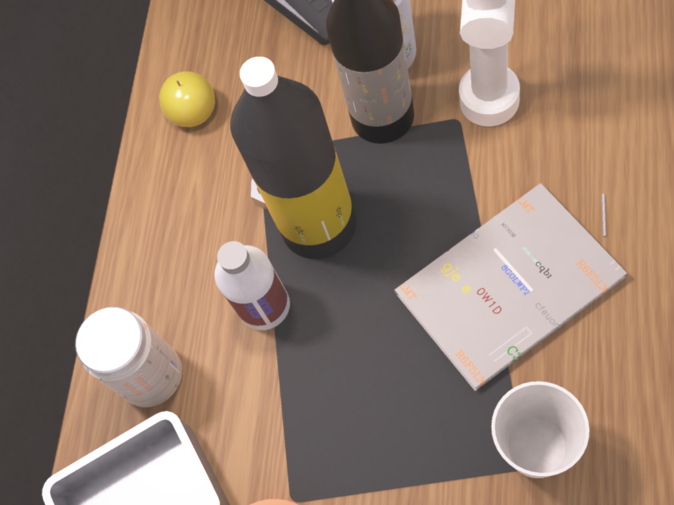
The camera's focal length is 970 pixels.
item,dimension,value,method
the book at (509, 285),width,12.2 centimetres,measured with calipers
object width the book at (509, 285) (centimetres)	12.2
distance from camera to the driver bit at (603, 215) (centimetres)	92.3
